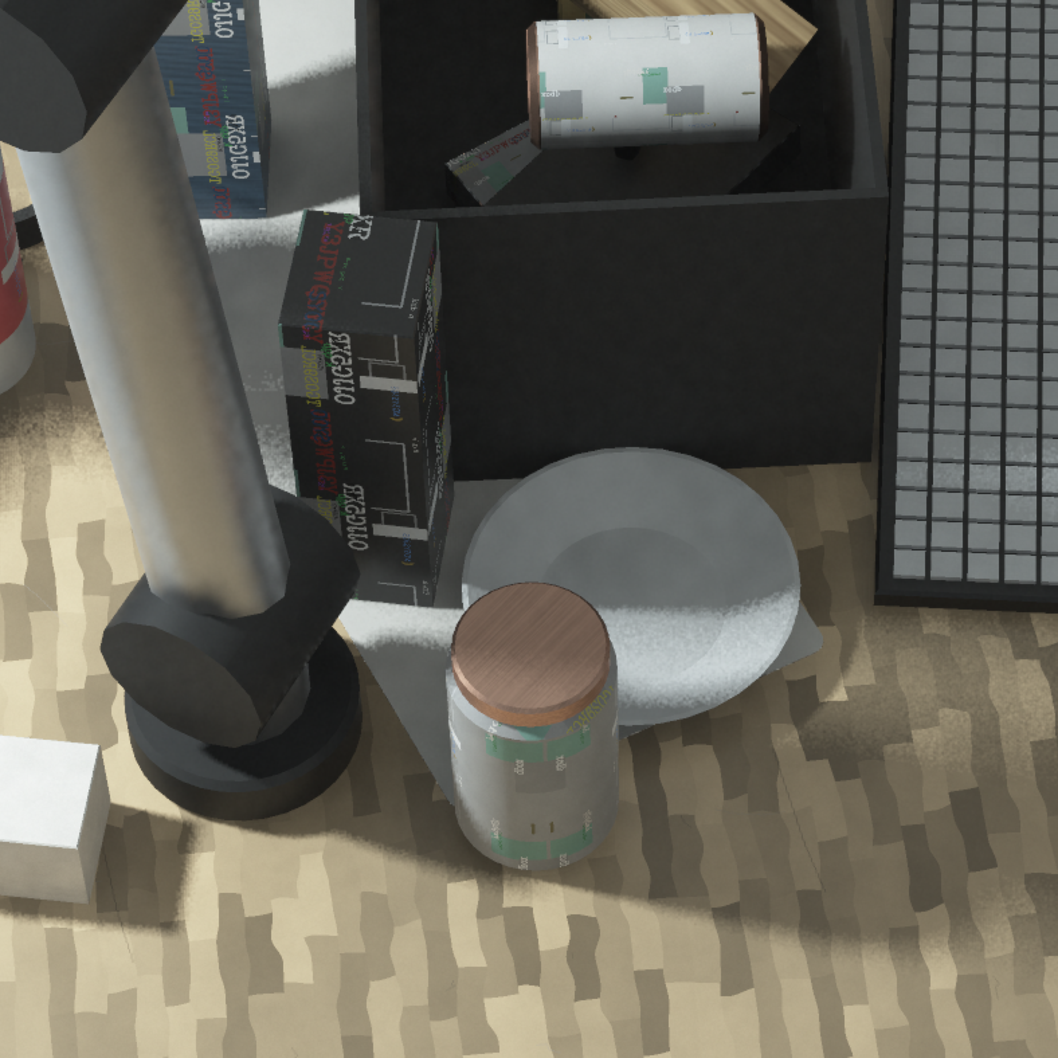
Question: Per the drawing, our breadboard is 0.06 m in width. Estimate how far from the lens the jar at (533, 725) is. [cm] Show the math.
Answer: Physical size ≈ 8.0 cm
Opposite edges: (449, 727), (616, 724)
Apparent size = √((616 - 449)² + (727 - 724)²) = 167 px
Focal length ≈ 4460 px
Depth = focal length × physical size / apparent size = 4460 × 8.0 / 167 = 213.7 cm
